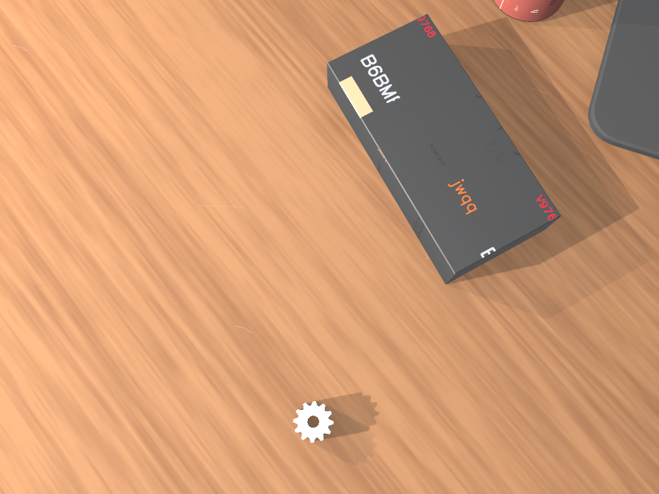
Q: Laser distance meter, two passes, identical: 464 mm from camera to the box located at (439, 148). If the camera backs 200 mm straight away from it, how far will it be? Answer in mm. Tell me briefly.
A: That comes to 664 mm.
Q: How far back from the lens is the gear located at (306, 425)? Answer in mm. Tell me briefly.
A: The camera is 437 mm from the gear located at (306, 425).
